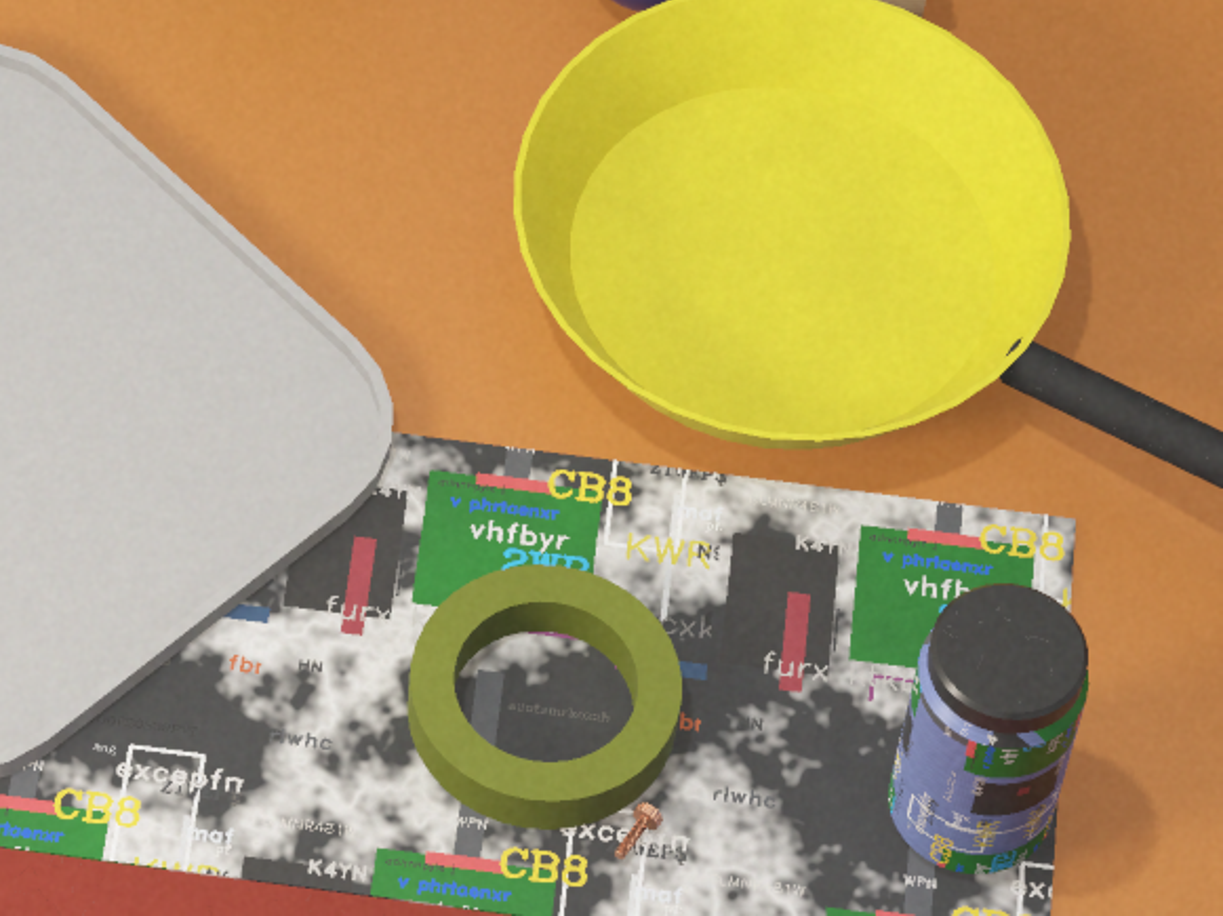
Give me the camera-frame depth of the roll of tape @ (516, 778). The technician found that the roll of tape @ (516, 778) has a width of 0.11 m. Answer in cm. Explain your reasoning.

True size ~ 11.0 cm (as stated)
Edge pixels: (409, 697), (680, 697)
Apparent size = 680 - 409 = 271 px
Focal length ~ 5680 px
Distance = focal length * true size / apparent size = 5680 * 11.0 / 271 = 230.6 cm
